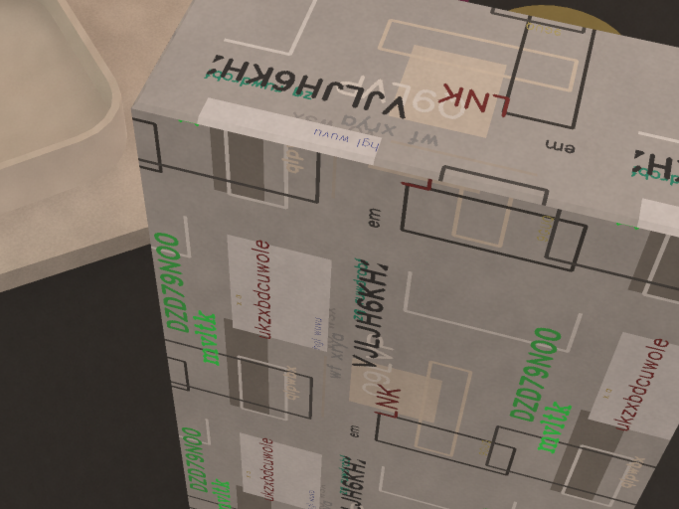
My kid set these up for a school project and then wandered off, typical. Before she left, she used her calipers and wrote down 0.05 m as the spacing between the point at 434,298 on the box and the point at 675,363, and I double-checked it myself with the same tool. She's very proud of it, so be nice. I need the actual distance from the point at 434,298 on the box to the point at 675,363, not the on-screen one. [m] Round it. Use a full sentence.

The 3D distance between the point at 434,298 on the box and the point at 675,363 comes to 0.05 m.

